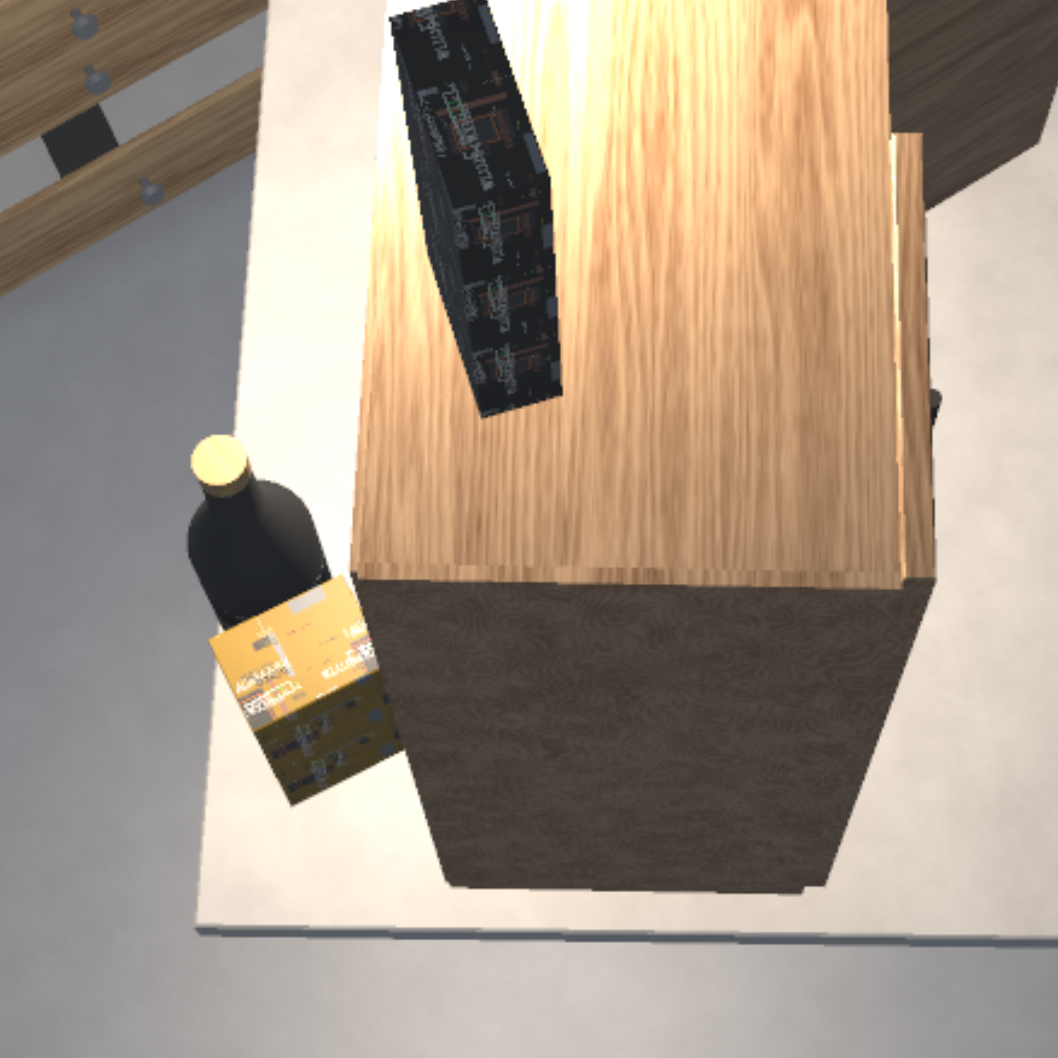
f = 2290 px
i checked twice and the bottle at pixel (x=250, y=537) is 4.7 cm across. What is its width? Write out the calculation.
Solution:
Physical size ≈ 4.7 cm (your figure)
There's nothing to calculate: the width is 4.7 cm.
